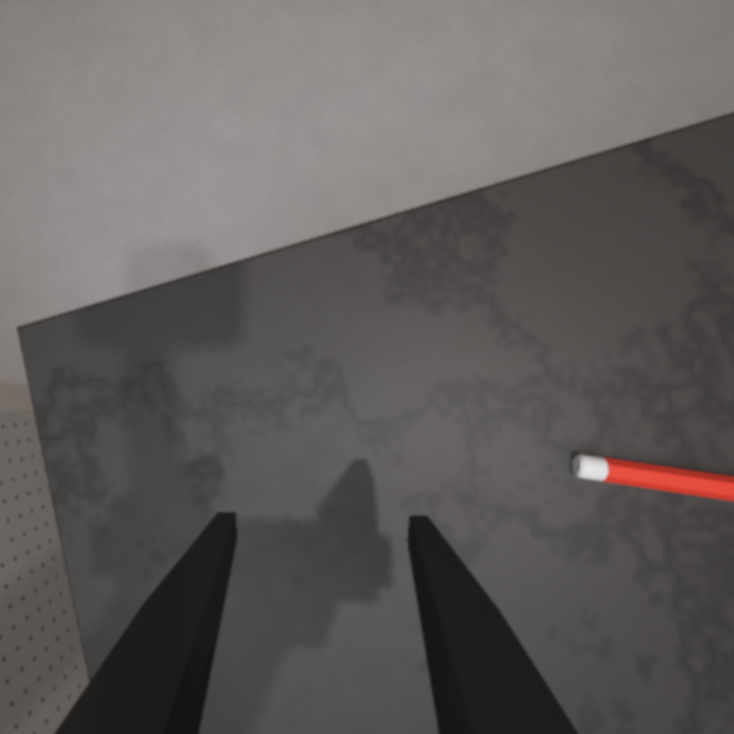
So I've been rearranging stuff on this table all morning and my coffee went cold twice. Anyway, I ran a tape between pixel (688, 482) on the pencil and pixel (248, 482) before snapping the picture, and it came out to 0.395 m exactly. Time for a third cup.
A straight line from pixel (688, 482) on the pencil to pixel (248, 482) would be 0.395 m long.
